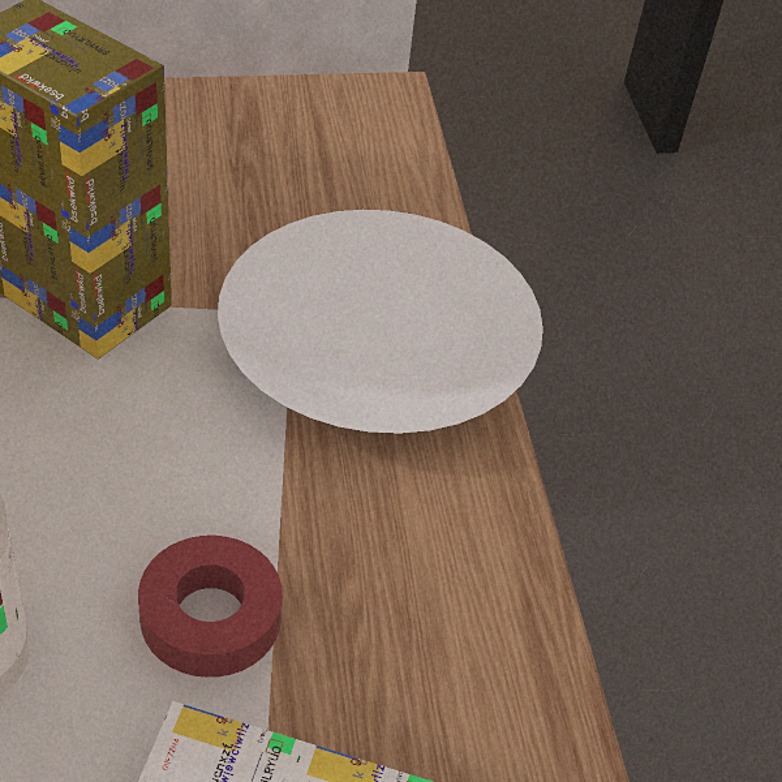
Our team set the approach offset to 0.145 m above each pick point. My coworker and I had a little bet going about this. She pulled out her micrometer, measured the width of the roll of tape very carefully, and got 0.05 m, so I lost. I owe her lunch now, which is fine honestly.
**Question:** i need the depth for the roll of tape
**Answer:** Approximately 0.47 m

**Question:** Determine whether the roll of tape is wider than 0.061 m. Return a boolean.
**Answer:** False

